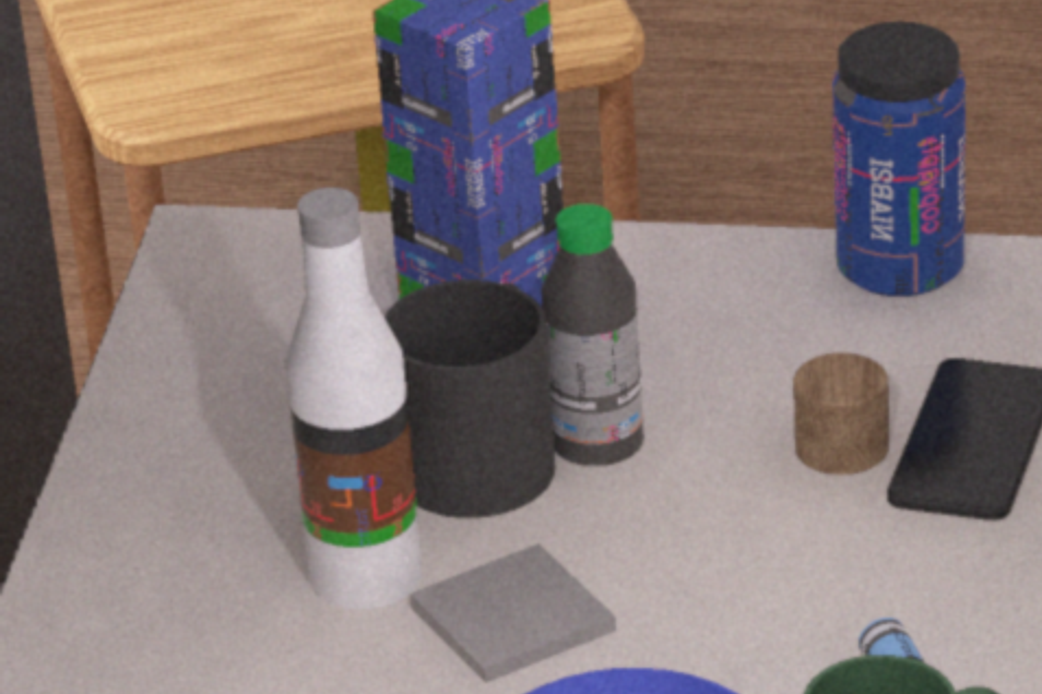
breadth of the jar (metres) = 0.07
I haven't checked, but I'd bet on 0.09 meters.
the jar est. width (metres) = 0.07
